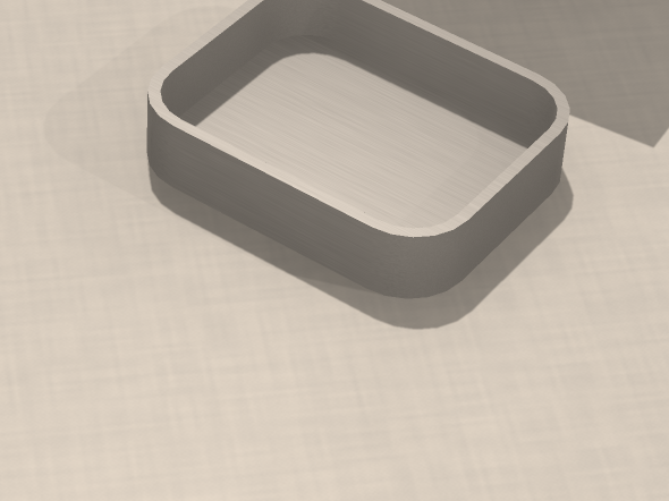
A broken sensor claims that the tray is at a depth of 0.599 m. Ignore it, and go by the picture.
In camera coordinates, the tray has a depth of 0.697 m.
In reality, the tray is 0.097 m wide.
